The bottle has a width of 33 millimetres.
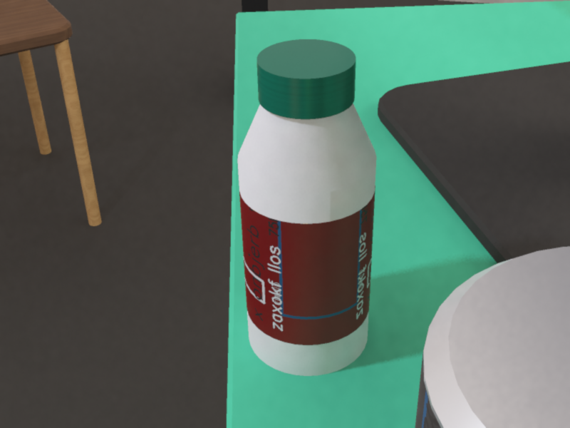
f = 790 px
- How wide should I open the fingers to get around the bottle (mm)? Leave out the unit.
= 33
